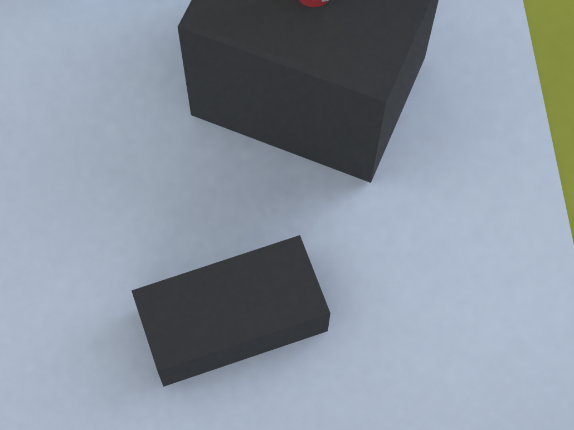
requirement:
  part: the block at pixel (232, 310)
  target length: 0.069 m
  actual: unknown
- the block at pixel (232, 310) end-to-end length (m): 0.077
